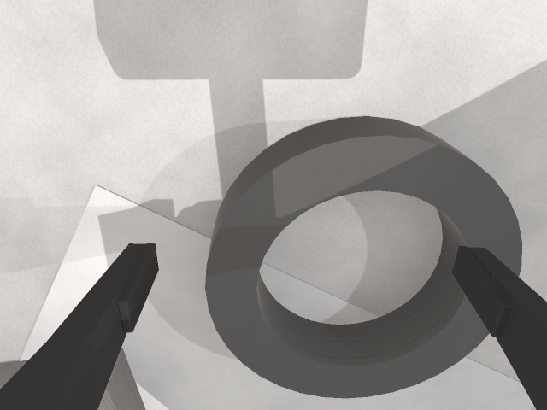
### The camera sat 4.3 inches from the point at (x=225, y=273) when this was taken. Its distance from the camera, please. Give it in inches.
4.3 inches

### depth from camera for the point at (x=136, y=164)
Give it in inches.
4.5 inches

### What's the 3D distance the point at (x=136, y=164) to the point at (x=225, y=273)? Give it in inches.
1.6 inches

